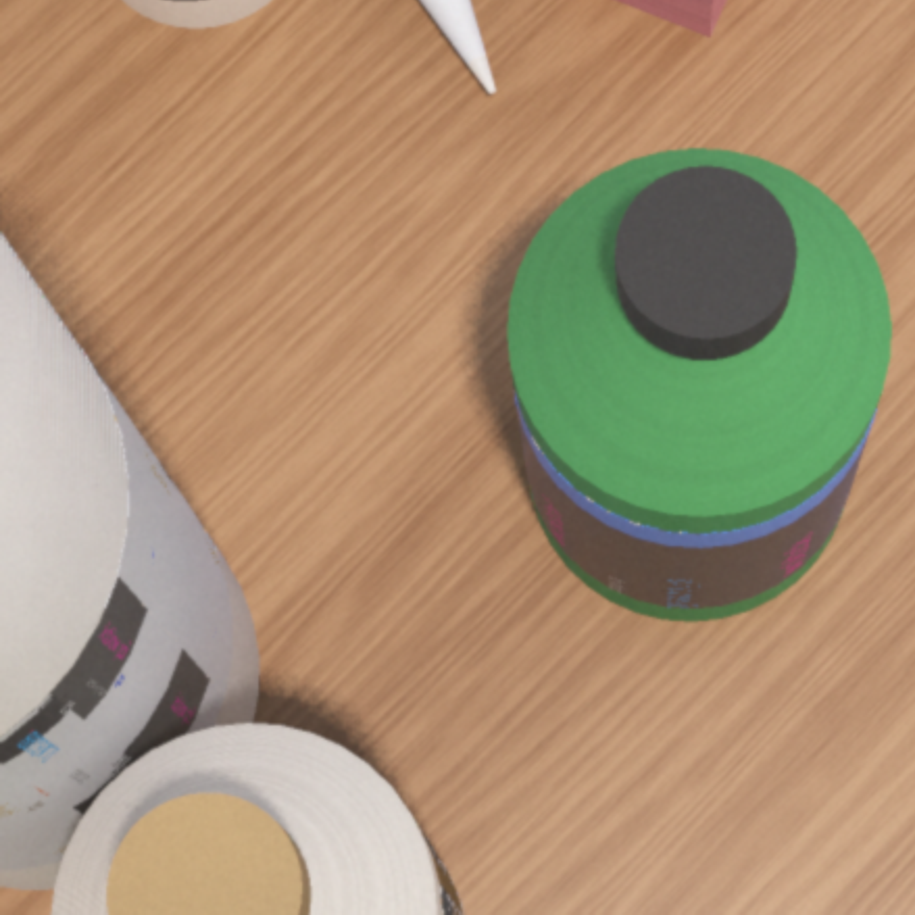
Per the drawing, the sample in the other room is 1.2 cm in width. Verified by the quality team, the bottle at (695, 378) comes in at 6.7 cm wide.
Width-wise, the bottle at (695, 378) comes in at 6.7 cm.
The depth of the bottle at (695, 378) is 46.7 cm.
